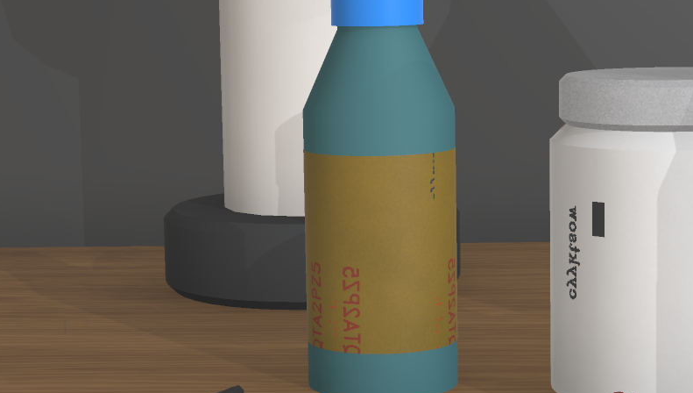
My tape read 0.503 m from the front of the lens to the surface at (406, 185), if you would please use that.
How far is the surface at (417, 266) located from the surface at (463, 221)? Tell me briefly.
The straight-line distance between the surface at (417, 266) and the surface at (463, 221) is 0.282 m.
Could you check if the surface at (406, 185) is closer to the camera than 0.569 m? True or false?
True.
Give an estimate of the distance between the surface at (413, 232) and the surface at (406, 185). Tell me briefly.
The surface at (413, 232) and the surface at (406, 185) are 0.013 m apart.
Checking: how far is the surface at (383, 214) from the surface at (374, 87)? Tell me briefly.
Measured point to point, the surface at (383, 214) and the surface at (374, 87) are 0.035 m apart.
